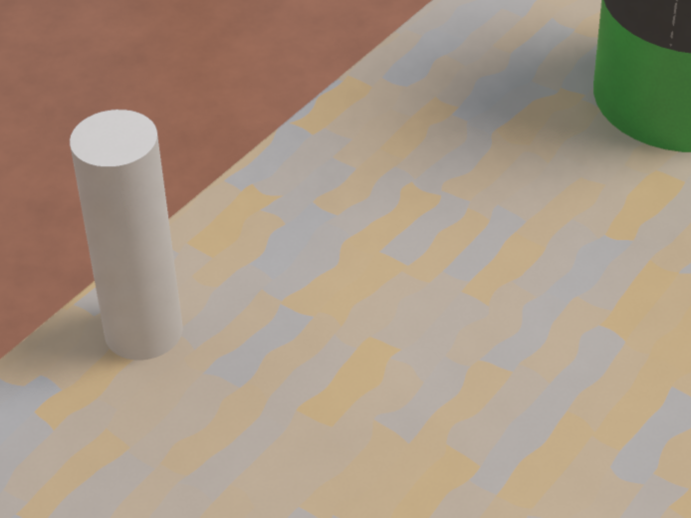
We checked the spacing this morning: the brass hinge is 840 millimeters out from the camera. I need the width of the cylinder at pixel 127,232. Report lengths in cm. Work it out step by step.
Distance from the camera ≈ 43.9 cm
Endpoints: (87, 240), (169, 229)
Size in pixels = √((169 - 87)² + (240 - 229)²) = 83 px
Focal length ≈ 1670 px
Real size = distance from the camera × size in pixels / focal length = 43.9 × 83 / 1670 = 2.2 cm
